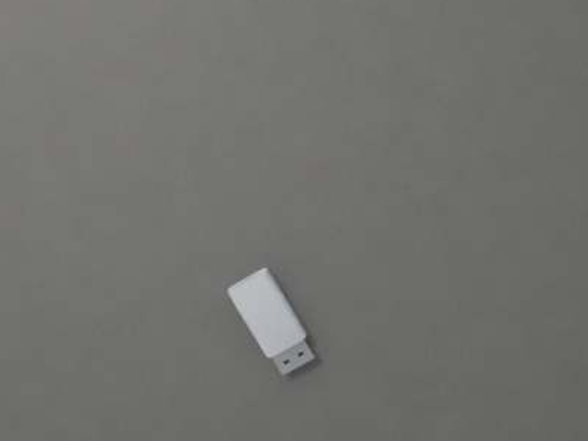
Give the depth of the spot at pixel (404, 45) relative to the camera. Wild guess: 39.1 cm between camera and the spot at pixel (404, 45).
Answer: around 23.3 cm
